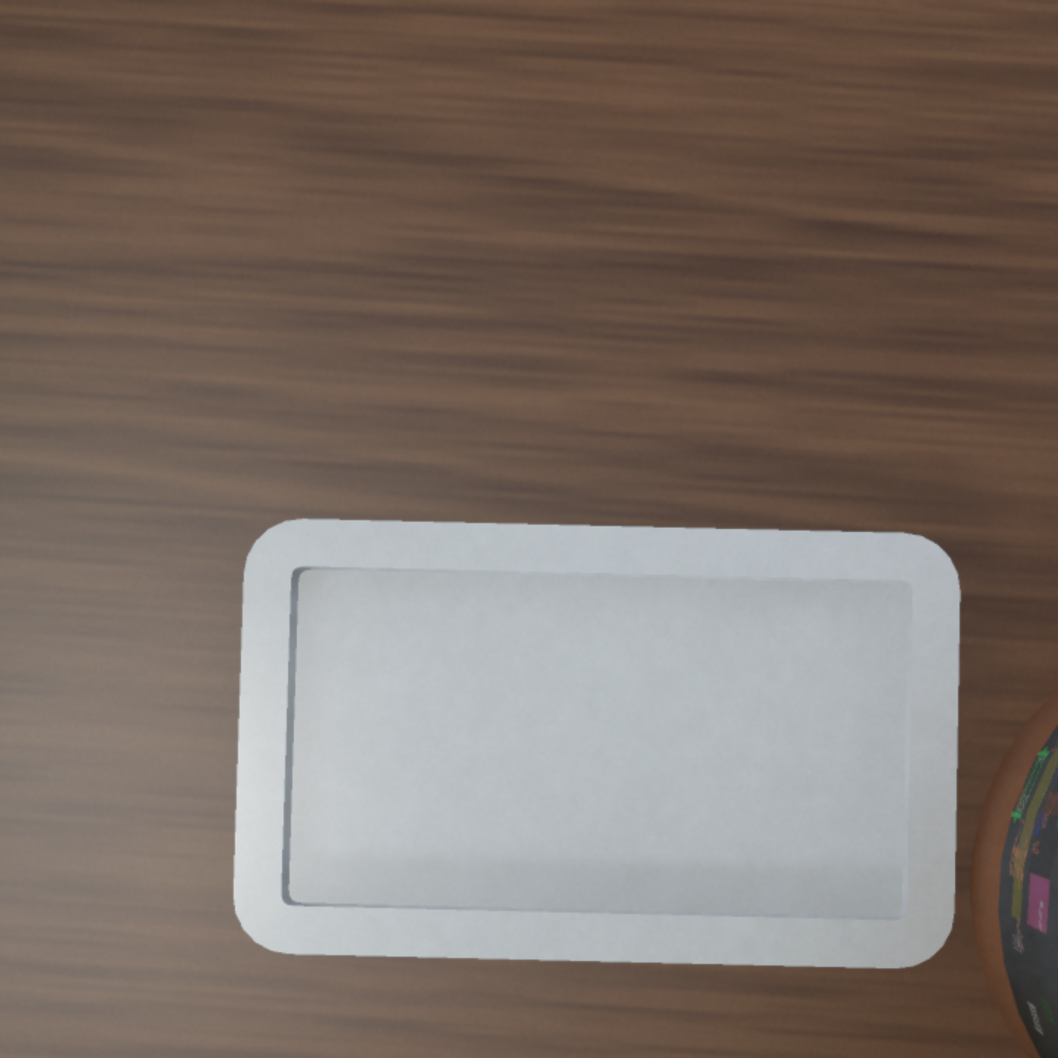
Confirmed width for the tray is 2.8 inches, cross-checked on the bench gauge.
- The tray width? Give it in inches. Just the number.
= 2.8
